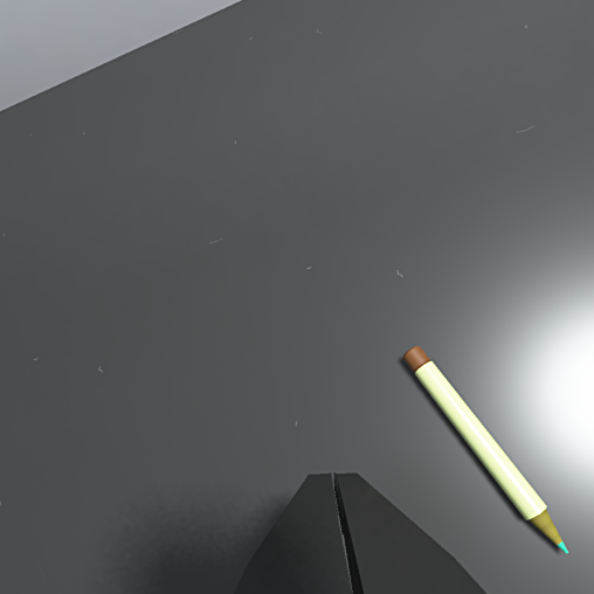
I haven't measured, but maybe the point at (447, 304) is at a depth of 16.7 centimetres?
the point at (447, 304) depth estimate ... 25 centimetres
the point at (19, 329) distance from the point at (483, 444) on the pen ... 29.9 centimetres
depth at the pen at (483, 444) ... 21.5 centimetres
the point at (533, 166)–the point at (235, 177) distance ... 17.7 centimetres
